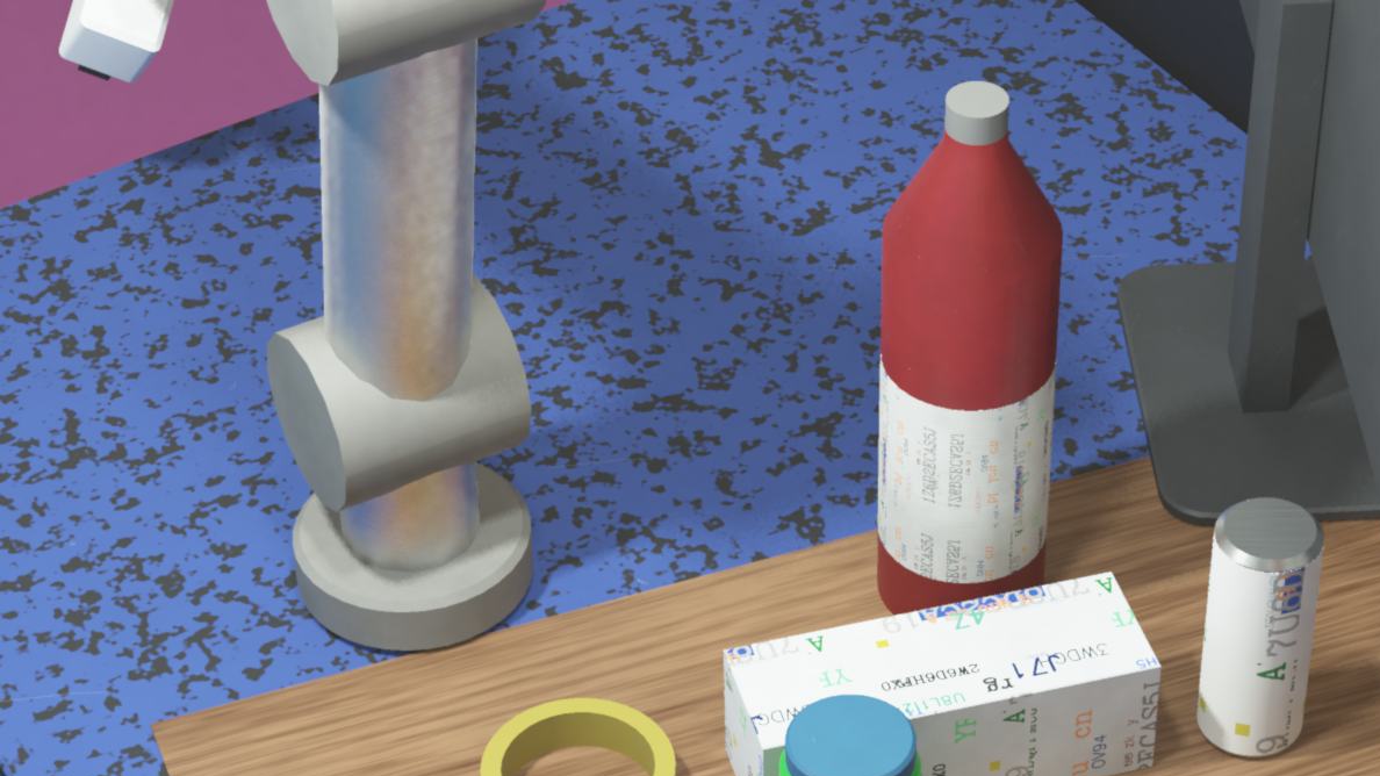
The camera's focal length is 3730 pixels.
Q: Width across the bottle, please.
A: 0.3ft
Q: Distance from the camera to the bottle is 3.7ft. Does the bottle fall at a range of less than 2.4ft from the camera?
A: no
